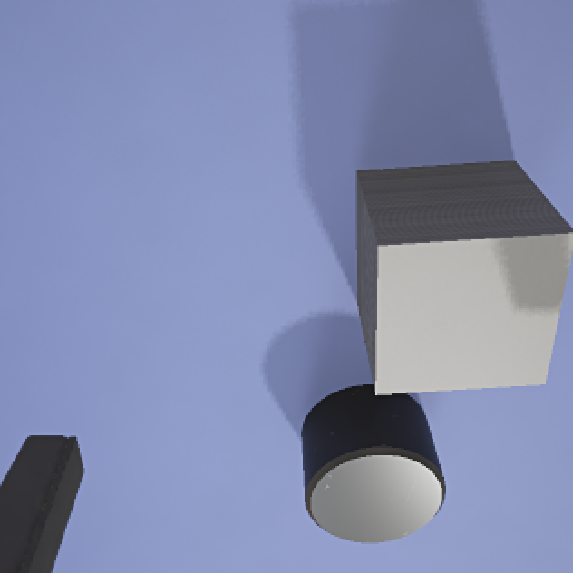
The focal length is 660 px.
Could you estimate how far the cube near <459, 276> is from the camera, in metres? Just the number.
0.13
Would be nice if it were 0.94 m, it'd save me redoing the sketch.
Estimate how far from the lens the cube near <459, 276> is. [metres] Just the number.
0.13
